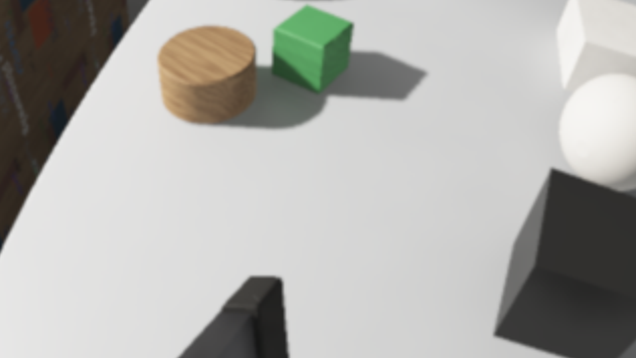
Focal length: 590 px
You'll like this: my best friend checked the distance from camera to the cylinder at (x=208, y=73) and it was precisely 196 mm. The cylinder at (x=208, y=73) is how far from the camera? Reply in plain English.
Along the camera's viewing axis, the cylinder at (x=208, y=73) is 196 mm out.
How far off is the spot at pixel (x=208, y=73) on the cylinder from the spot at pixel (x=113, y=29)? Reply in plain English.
Measured point to point, the spot at pixel (x=208, y=73) on the cylinder and the spot at pixel (x=113, y=29) are 705 mm apart.
